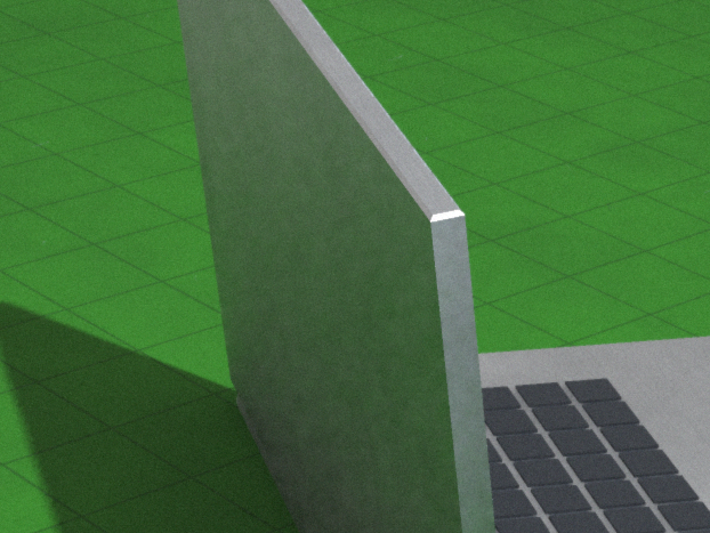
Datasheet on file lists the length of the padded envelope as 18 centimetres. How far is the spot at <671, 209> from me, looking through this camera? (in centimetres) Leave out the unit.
116.9
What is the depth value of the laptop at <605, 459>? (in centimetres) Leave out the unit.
92.2
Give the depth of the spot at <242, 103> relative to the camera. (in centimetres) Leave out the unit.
82.5
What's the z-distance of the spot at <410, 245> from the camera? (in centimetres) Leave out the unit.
62.9
